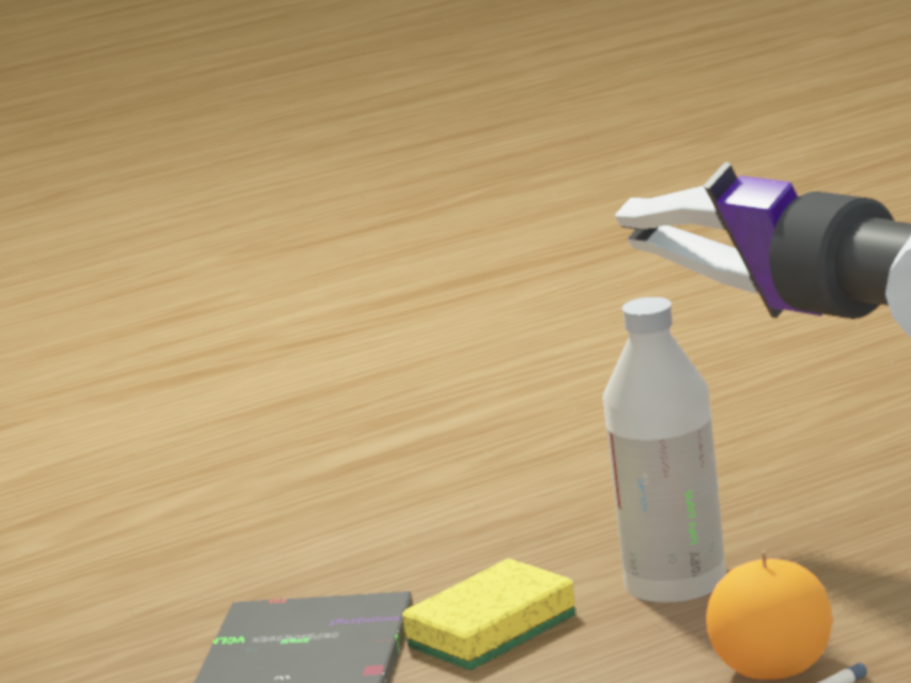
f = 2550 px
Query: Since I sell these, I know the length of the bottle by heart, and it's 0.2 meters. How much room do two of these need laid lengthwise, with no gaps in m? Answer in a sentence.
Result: It works out to 0.4 meters.
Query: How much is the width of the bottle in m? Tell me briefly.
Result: 0.07 meters wide.
